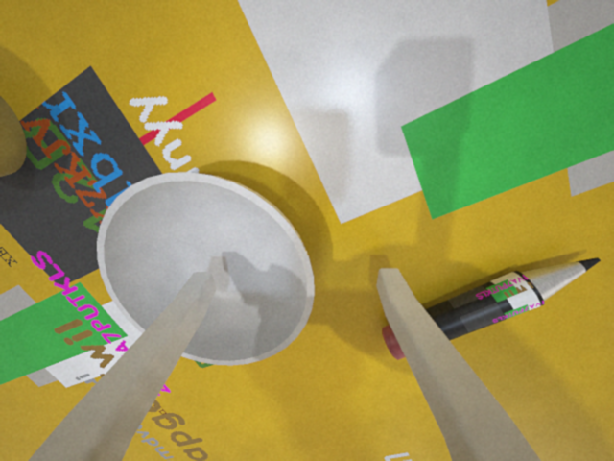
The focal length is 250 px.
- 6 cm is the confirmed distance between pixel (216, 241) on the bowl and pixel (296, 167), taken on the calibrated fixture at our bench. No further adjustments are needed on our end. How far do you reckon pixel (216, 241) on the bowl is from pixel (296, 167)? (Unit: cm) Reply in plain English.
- It comes to 6 cm.
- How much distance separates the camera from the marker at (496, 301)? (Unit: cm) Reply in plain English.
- Depth: 12.2 cm.
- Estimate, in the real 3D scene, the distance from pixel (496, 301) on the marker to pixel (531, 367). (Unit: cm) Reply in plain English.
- 7.6 cm
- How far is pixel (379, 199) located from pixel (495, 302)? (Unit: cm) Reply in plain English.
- I get 7.5 cm.
